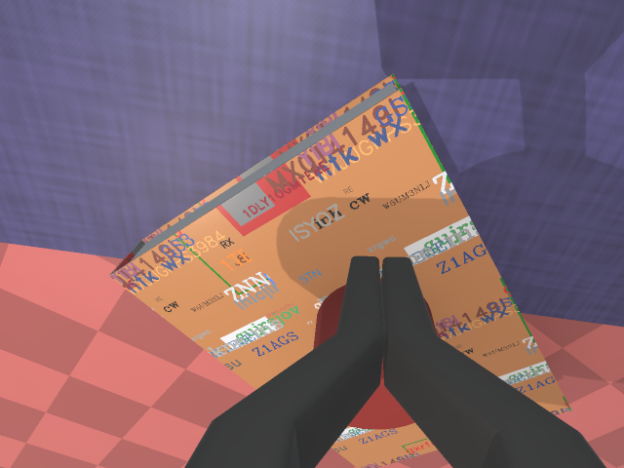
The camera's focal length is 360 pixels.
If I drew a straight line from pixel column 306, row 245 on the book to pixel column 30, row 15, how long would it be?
11 cm
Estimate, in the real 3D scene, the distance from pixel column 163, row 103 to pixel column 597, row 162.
15.9 cm
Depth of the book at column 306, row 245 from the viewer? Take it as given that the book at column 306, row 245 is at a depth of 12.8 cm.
12.8 cm
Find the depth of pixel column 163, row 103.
13.1 cm
